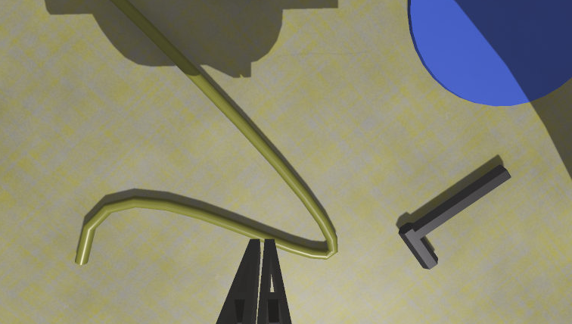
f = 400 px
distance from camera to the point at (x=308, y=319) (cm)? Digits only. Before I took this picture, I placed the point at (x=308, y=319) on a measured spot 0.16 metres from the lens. 16
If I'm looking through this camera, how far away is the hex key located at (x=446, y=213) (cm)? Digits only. 14.5
